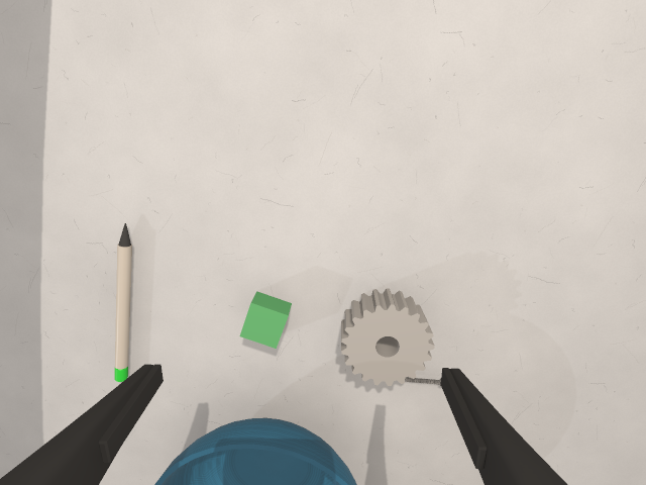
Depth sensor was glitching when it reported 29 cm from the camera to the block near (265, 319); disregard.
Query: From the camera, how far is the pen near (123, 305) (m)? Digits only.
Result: 0.225
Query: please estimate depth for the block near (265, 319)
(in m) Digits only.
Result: 0.214
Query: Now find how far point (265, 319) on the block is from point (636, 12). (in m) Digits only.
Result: 0.236
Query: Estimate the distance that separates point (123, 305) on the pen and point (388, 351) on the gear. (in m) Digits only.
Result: 0.157
